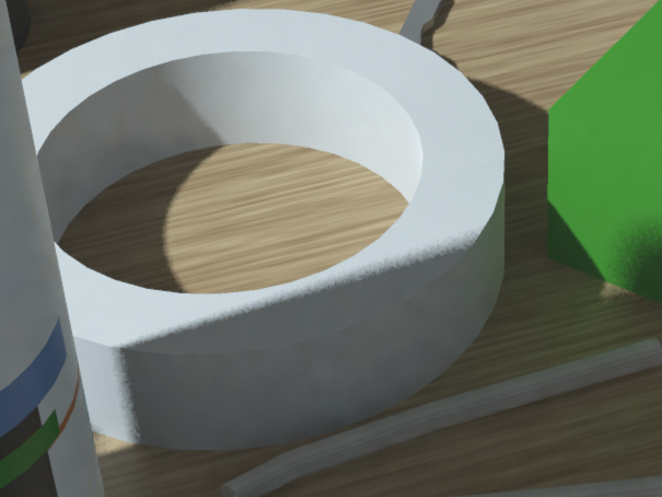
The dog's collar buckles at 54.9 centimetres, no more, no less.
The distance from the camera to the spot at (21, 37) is 46.6 centimetres.
